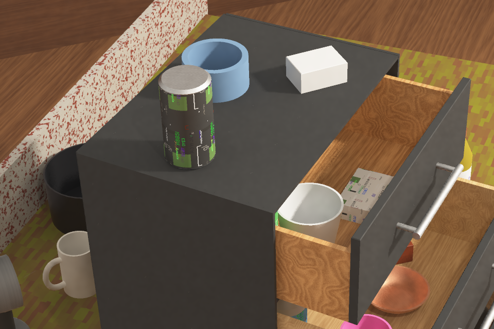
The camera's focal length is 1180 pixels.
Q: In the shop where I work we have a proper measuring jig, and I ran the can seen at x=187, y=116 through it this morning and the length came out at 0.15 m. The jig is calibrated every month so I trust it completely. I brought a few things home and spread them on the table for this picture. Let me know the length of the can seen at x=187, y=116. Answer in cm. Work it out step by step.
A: Real size ≈ 15.0 cm (your figure)
No estimate is needed, so the answer is 15.0 cm.
